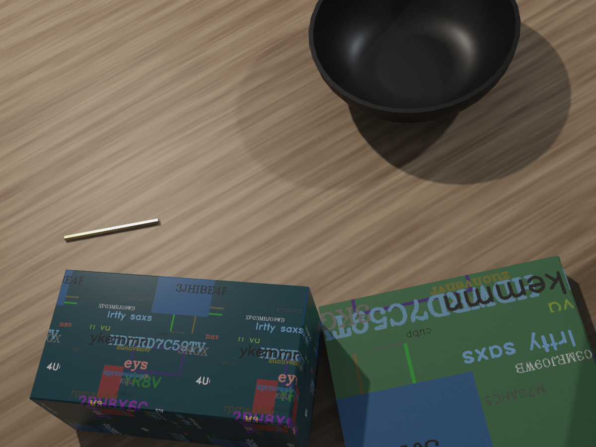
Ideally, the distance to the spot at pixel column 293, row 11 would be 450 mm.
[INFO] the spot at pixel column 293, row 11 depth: 625 mm
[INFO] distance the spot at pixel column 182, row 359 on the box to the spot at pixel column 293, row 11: 293 mm
